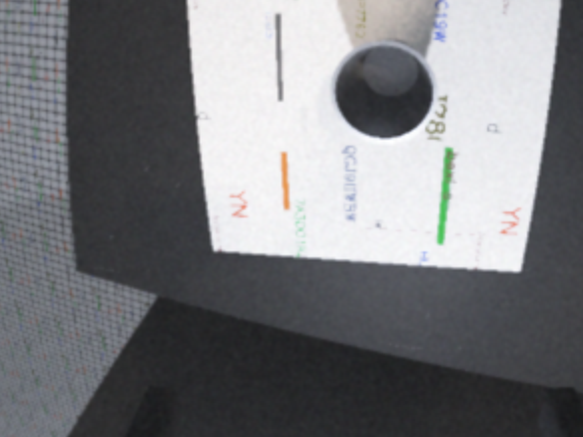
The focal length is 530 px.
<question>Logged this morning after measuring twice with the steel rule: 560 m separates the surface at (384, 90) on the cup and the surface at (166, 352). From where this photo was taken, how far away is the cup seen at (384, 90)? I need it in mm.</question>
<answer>401 mm</answer>
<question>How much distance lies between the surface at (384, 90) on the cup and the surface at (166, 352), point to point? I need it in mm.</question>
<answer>That 560 m doesn't fit this picture. I'd estimate 563 mm.</answer>
